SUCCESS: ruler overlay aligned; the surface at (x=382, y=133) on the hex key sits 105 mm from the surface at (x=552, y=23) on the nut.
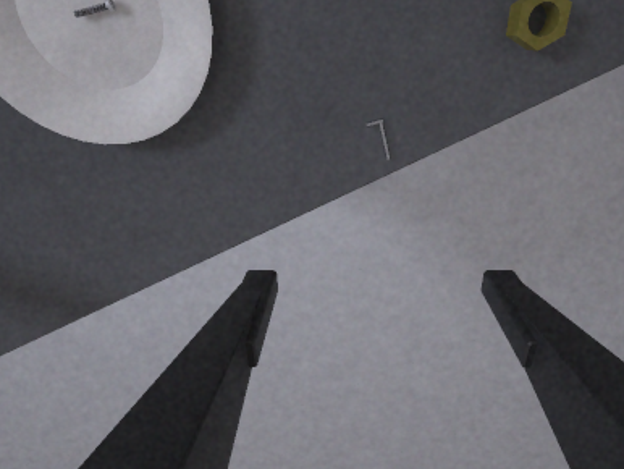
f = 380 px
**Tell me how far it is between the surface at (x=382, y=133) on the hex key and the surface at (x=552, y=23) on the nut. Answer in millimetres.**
105

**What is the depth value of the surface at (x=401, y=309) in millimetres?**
1224

